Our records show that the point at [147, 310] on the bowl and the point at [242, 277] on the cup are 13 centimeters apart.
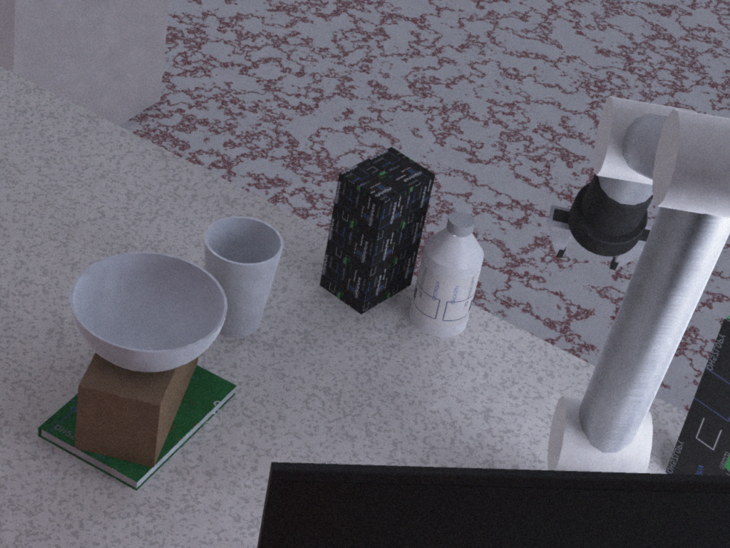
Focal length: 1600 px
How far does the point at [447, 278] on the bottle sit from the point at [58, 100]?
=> It comes to 63.7 centimeters.
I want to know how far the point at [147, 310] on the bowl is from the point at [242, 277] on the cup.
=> 13 centimeters, going by the figure you gave.
